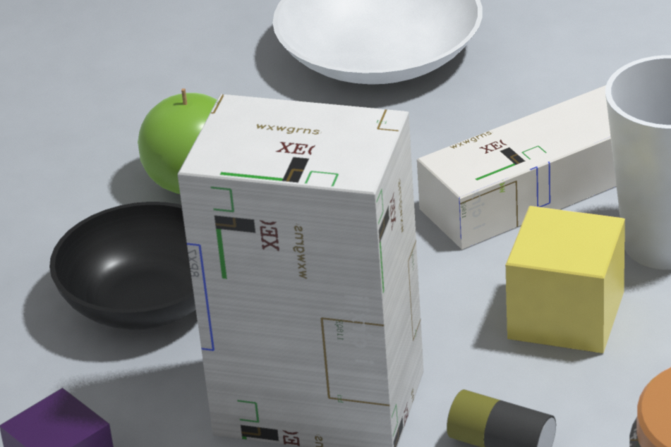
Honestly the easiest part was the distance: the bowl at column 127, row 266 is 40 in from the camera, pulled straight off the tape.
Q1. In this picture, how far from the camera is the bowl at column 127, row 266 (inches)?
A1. 40

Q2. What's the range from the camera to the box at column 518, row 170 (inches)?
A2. 39.8

